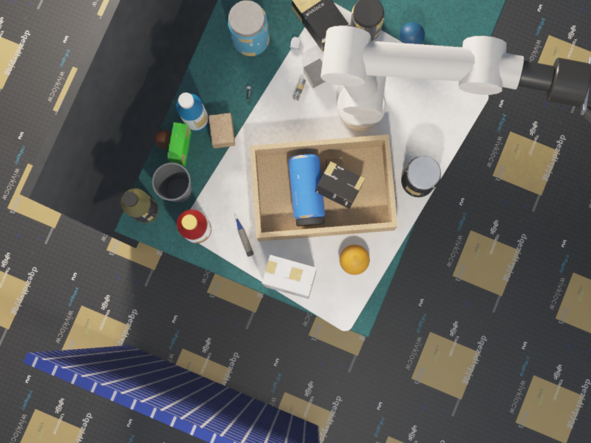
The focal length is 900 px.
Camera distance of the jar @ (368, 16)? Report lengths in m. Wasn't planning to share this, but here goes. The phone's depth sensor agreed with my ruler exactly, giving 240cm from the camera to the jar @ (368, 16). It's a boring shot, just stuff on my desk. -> 2.4 m
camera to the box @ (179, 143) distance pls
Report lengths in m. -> about 2.42 m
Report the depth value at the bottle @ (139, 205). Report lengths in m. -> about 2.31 m
